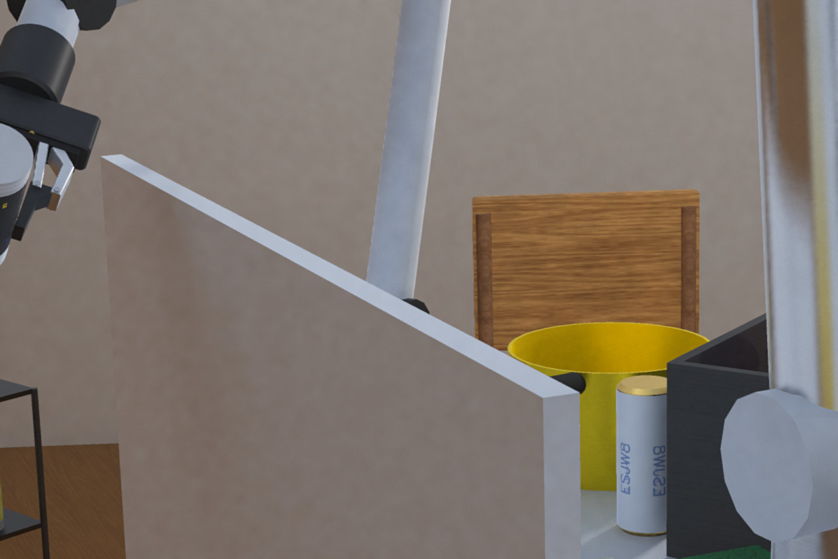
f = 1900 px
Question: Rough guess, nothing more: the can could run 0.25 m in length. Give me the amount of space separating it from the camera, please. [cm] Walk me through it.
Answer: Real span ≈ 14.0 cm
Opposite edges: (641, 376), (641, 536)
Apparent span = 536 − 376 = 160 px
Depth = focal length × real span ÷ apparent span = 1900 × 14.0 ÷ 160 = 166.2 cm
